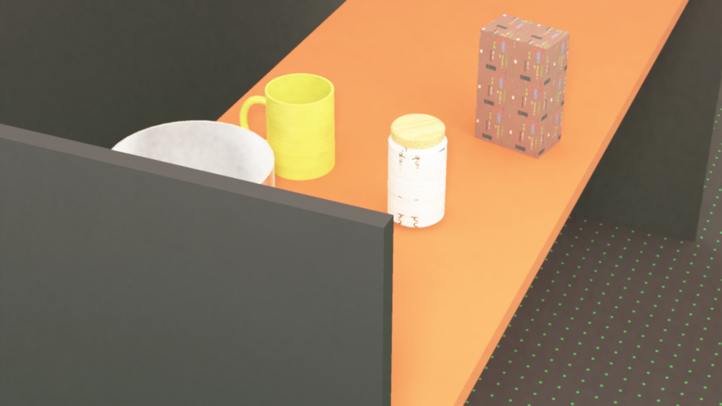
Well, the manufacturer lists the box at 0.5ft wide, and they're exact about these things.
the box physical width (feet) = 0.5
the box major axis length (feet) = 0.8
